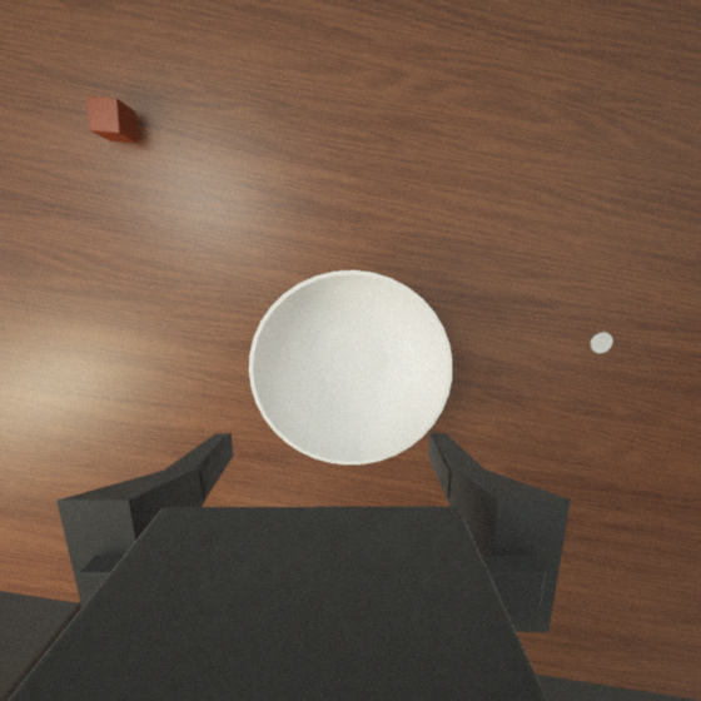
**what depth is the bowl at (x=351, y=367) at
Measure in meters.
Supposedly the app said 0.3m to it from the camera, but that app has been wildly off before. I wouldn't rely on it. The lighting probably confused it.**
0.336

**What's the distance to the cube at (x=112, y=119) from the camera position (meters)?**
0.267

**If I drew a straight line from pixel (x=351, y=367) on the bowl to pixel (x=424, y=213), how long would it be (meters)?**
0.16

